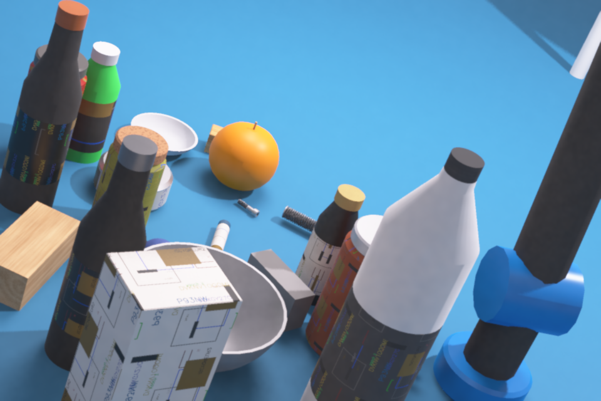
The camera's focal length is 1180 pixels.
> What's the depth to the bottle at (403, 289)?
997 millimetres
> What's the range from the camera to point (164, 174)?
1330 millimetres
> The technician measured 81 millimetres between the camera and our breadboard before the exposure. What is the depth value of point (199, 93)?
1596 millimetres
